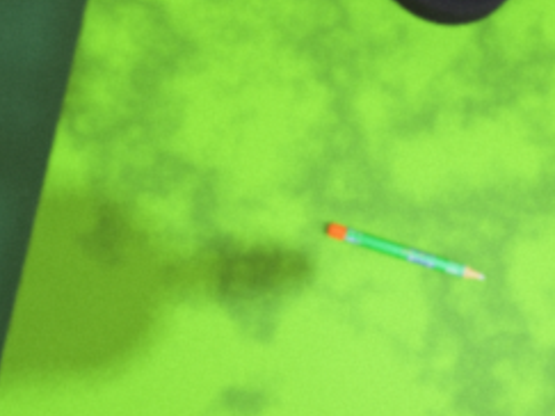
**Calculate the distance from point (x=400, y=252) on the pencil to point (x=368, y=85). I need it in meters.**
0.09

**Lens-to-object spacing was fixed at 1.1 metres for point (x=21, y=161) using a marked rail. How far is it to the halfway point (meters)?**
0.55

